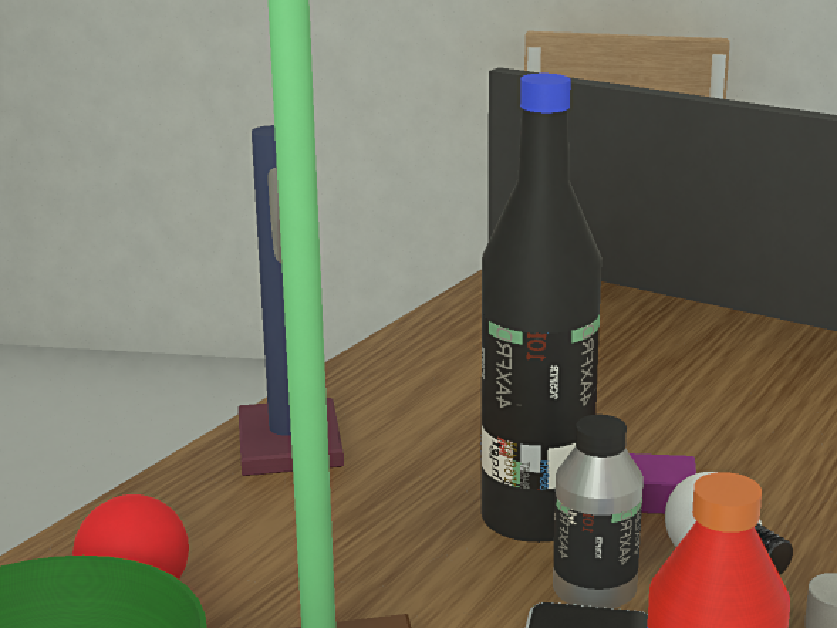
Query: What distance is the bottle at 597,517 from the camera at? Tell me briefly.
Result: Roughly 0.809 meters from the viewpoint.
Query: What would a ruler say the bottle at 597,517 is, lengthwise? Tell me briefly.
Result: I'd put the bottle at 597,517 at 0.117 meters.
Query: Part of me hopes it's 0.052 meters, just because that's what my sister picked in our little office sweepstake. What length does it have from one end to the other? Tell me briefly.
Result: It's 0.117 meters long.
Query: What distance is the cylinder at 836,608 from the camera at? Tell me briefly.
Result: I'd estimate 0.796 meters.
